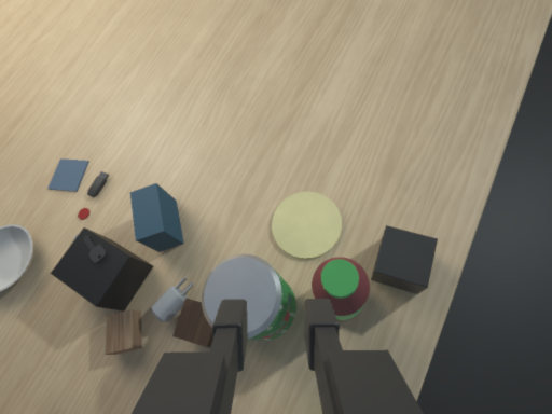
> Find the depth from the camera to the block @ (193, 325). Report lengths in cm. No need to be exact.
36 centimetres
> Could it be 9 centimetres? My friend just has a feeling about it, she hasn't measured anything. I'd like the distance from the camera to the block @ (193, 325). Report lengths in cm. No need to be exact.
36 centimetres
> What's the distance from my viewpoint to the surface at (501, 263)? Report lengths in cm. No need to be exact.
119 centimetres
